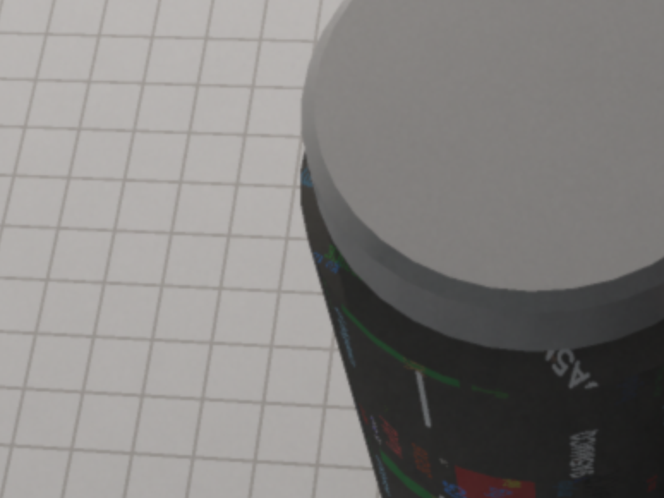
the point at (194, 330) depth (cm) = 36
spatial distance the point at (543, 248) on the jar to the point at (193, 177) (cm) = 19
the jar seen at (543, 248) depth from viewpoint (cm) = 20
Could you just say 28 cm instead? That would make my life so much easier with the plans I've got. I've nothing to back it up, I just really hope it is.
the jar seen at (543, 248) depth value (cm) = 20
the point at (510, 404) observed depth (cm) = 22
